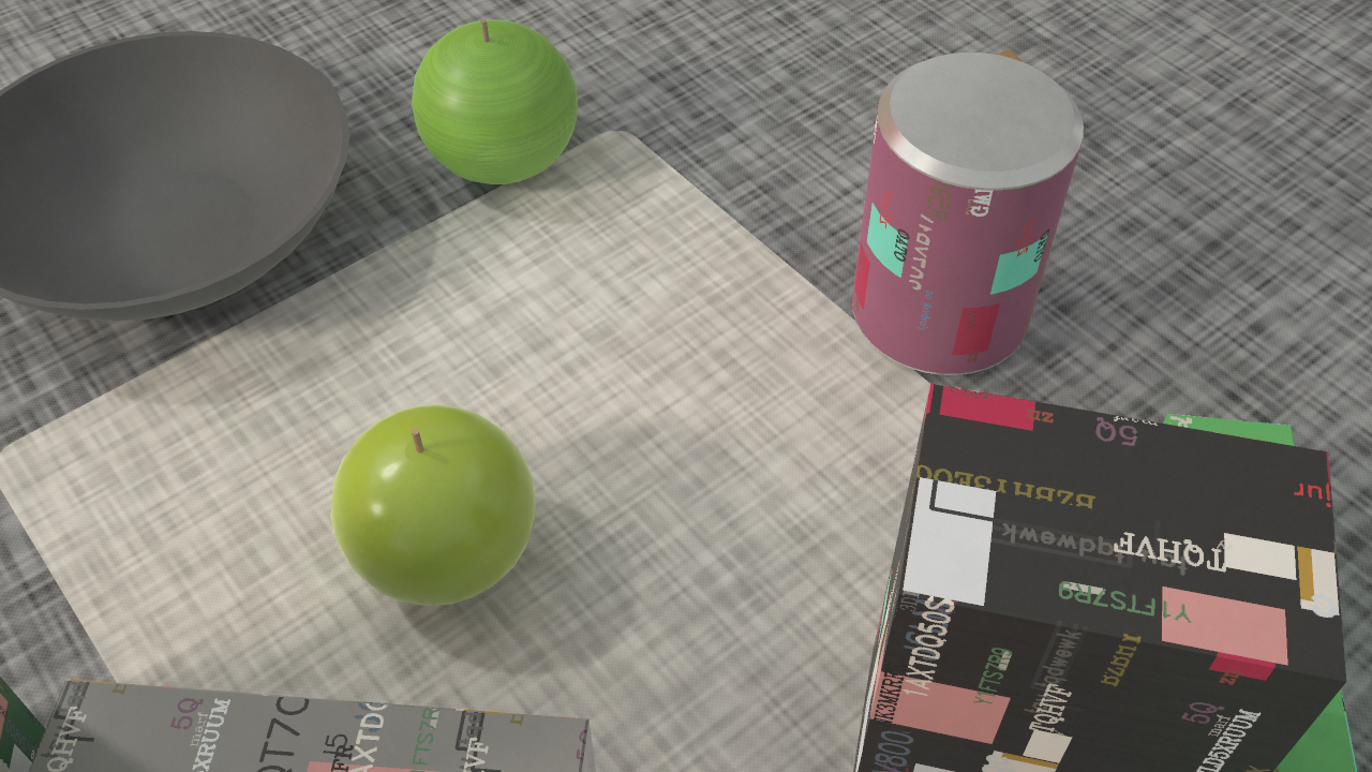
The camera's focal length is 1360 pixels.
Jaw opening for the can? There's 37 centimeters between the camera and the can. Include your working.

Distance: about 37.0 cm (as stated)
Opposite edges: (868, 186), (1053, 239)
Size in the image = sqrt((1053 - 868)^2 + (239 - 186)^2) = 192 px
Real size = distance * size in the image / focal length = 37.0 * 192 / 1360 = 5.2 cm
